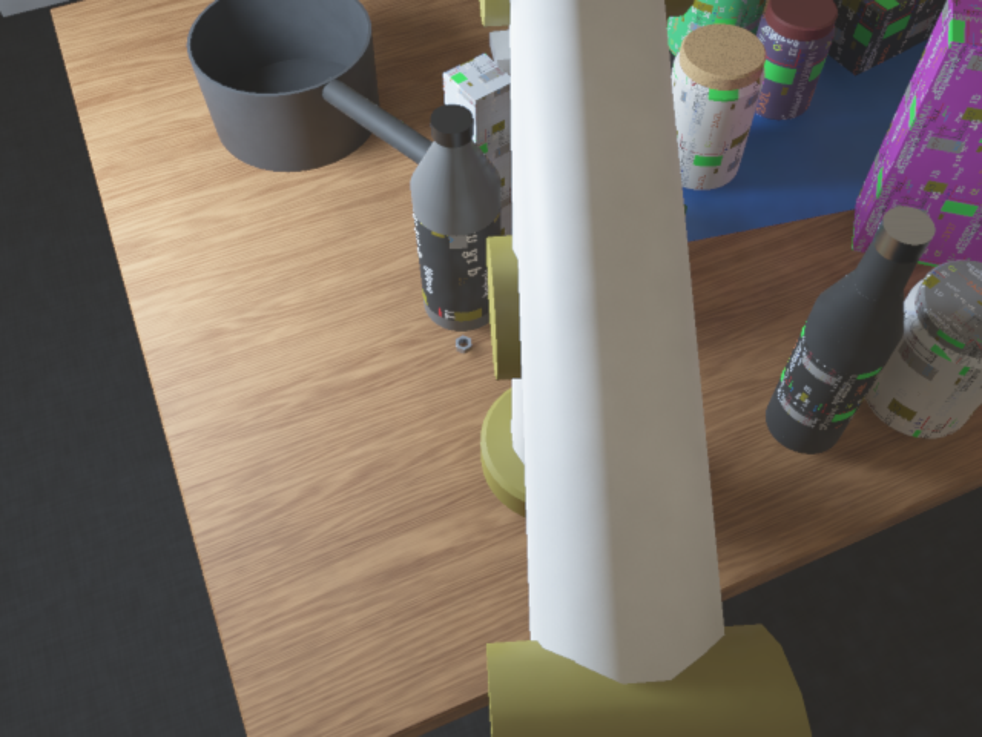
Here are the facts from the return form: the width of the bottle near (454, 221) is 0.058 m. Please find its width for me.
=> 0.058 m.
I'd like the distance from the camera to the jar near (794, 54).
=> Approx. 0.778 m.
